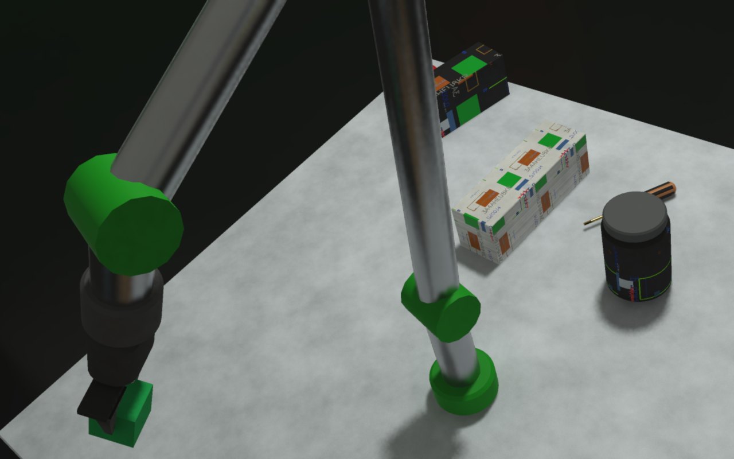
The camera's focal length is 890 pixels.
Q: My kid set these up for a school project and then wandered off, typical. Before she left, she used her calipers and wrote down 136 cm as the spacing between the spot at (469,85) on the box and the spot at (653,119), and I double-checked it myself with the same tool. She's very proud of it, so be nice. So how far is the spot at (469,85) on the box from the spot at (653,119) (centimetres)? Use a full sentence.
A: Going straight from the spot at (469,85) on the box to the spot at (653,119) covers 136 cm.
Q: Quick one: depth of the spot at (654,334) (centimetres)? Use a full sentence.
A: The z-distance from the camera to the spot at (654,334) is 136.7 cm.
